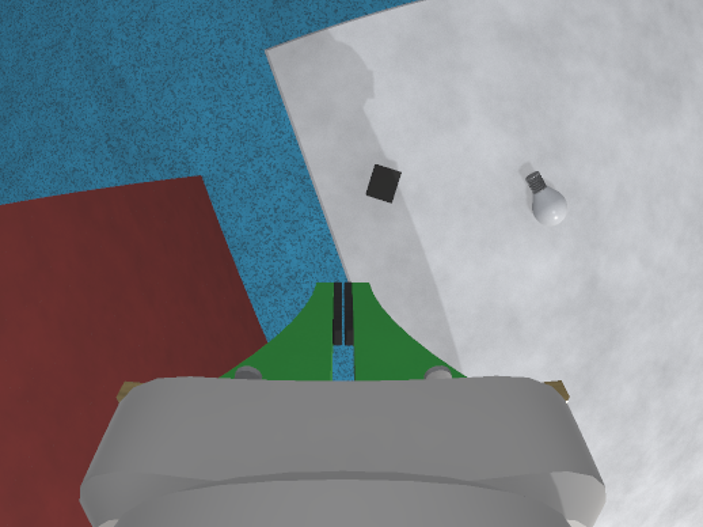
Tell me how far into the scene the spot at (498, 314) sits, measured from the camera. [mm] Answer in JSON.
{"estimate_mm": 329}
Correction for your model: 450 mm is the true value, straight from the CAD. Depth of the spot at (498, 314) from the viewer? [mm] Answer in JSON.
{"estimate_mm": 450}
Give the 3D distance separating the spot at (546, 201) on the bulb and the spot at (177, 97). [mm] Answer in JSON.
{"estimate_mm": 1598}
